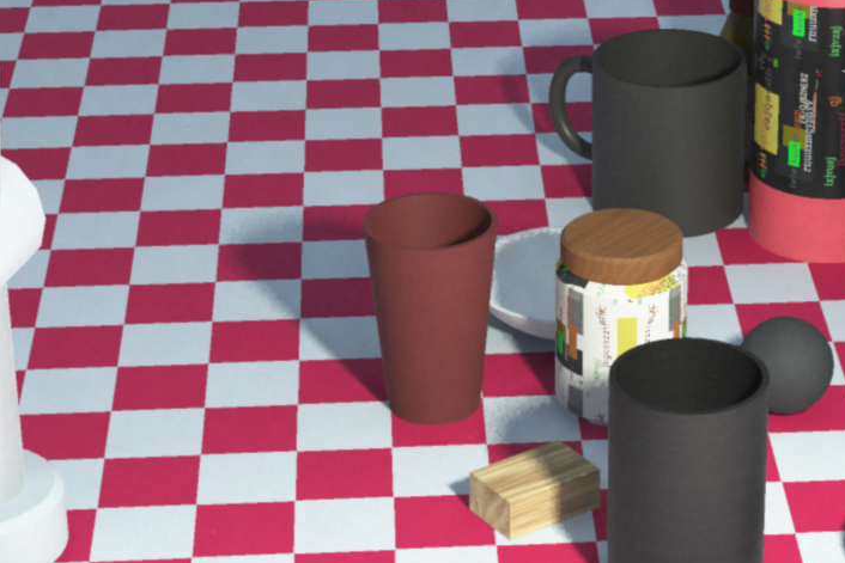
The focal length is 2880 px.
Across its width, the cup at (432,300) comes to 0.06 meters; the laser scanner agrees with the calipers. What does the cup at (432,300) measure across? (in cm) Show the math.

True size = 6.0 cm (as stated)
Answer: 6.0 cm
